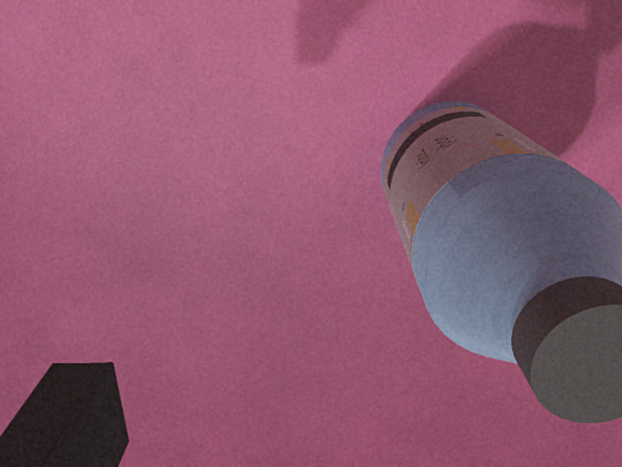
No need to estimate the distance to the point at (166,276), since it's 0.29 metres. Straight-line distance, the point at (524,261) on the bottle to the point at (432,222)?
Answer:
approximately 0.032 metres
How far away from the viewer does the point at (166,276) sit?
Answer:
0.29 metres
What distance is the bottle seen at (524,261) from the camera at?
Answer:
approximately 0.141 metres
